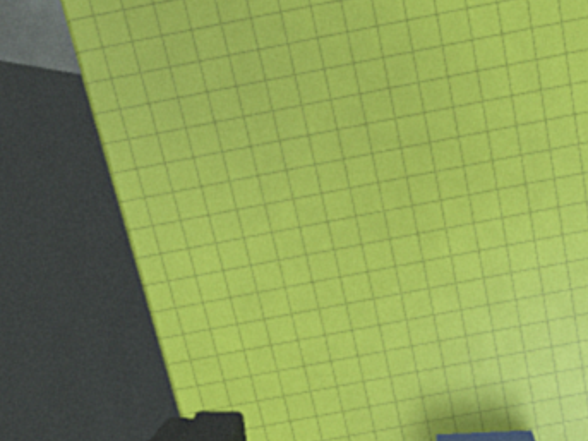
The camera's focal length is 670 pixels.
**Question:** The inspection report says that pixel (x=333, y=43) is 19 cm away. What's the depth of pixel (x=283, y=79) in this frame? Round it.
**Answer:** 19 cm from the camera.

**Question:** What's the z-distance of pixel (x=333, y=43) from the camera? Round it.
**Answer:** The depth is 19 cm.

